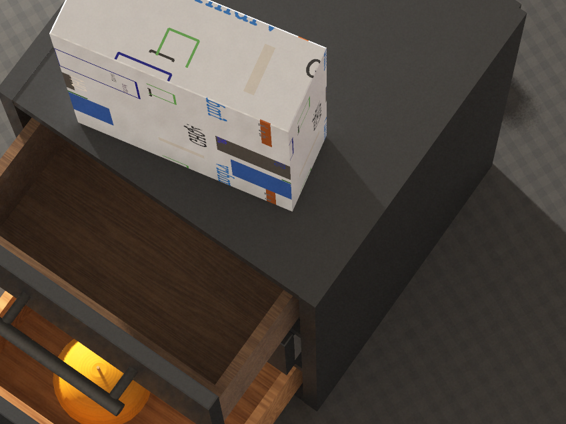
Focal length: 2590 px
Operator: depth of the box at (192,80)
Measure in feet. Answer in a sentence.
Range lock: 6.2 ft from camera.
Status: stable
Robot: The distance between the lens and the box at (192,80) is 6.2 ft.
